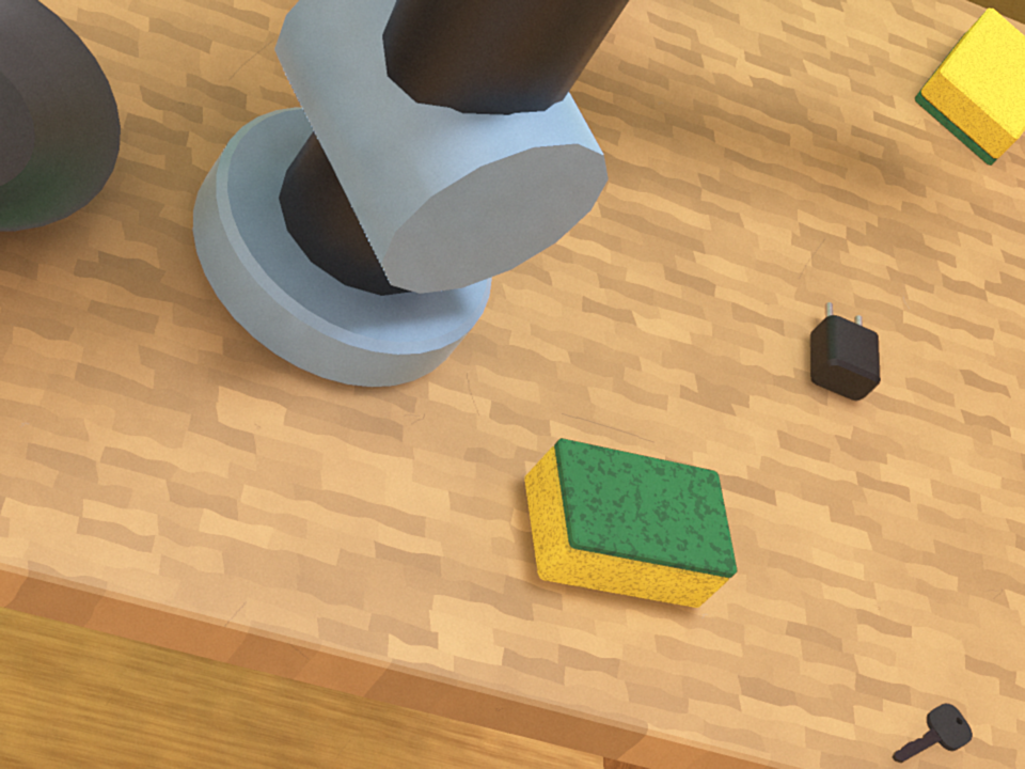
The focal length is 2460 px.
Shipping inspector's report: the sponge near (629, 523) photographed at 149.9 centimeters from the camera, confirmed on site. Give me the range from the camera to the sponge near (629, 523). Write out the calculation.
Depth: about 149.9 cm, as given
There's nothing to calculate: the depth is 149.9 cm.
